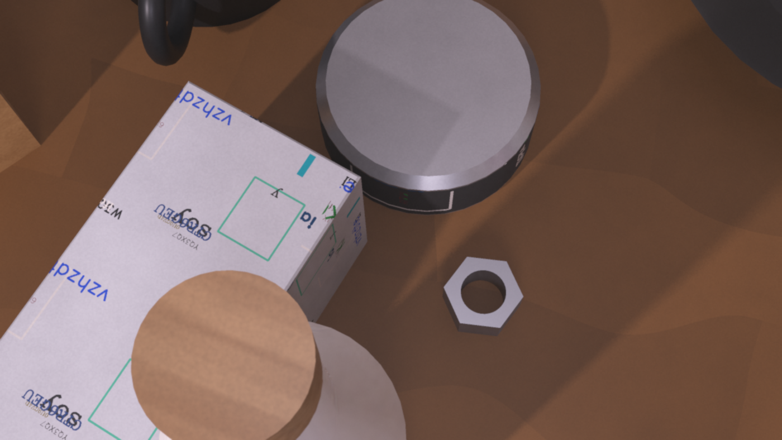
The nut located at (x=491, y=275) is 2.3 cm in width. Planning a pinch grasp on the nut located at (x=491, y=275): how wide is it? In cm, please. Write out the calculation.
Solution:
True size = 2.3 cm (given)
Answer: 2.3 cm
